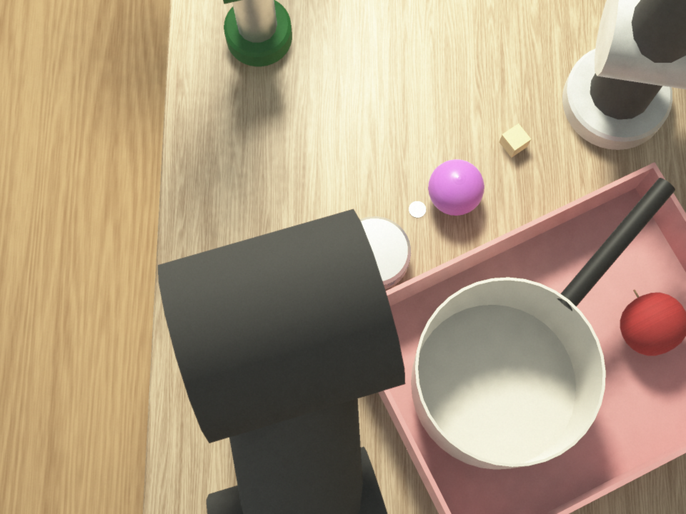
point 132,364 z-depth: 1914 millimeters.
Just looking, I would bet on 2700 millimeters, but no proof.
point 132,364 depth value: 1914 millimeters.
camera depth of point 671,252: 1195 millimeters.
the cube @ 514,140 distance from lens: 1209 millimeters.
